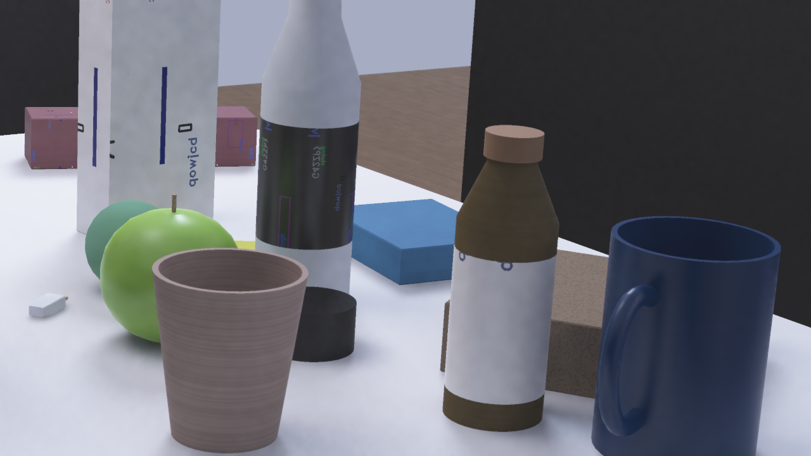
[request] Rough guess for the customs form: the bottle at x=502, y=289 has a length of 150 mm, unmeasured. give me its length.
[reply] roughly 157 mm
